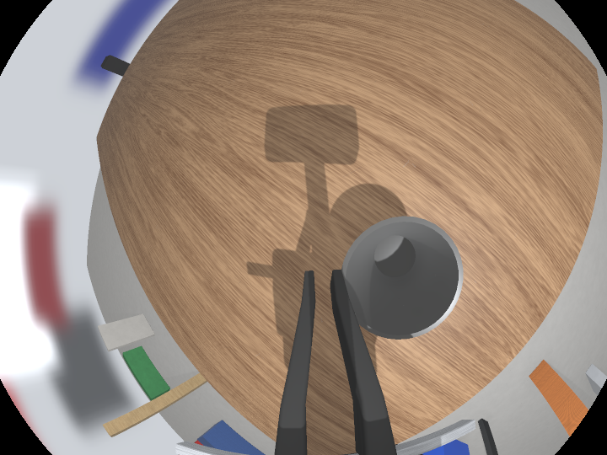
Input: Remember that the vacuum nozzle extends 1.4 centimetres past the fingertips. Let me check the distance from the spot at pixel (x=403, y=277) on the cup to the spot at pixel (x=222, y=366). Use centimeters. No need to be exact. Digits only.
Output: 34
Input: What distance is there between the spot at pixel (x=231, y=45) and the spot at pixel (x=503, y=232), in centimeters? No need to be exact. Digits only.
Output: 56
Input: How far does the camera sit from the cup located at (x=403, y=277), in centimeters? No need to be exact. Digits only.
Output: 20
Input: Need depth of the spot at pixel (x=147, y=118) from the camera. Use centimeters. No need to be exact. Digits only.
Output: 43
